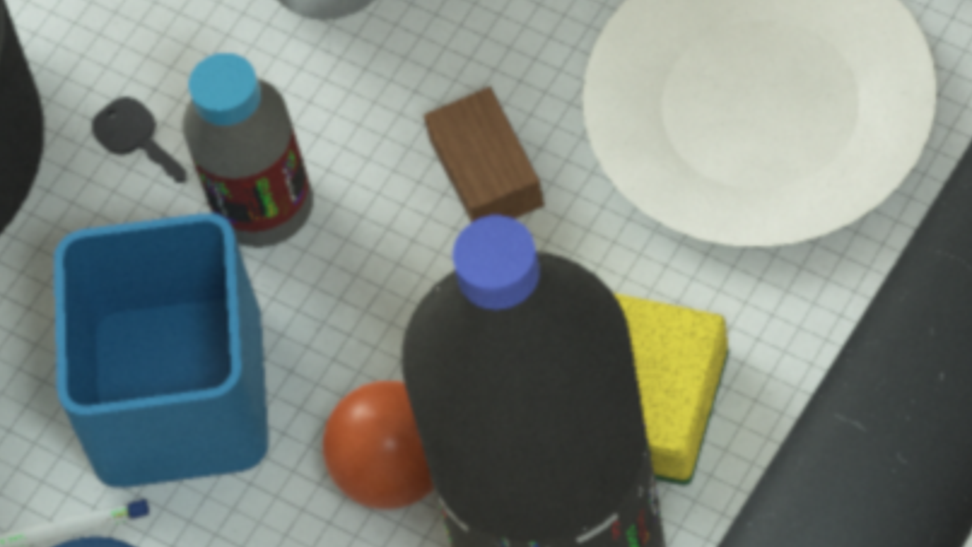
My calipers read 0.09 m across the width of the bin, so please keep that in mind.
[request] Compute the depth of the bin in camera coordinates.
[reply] 1.61 m
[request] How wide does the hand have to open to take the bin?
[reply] 0.09 m
